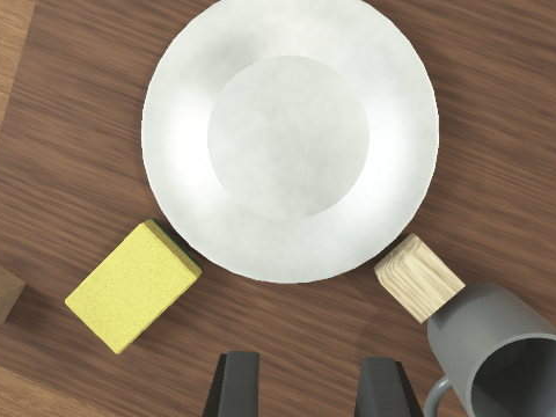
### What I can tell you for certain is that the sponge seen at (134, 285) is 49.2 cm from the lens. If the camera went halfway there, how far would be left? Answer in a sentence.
That comes to 24.6 cm.

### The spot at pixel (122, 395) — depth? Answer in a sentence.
The camera is 55.2 cm from the spot at pixel (122, 395).

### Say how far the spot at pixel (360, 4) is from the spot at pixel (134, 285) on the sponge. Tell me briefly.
Straight line: 34.7 cm.

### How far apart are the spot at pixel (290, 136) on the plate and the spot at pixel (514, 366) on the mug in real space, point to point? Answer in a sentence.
I get 32.6 cm.

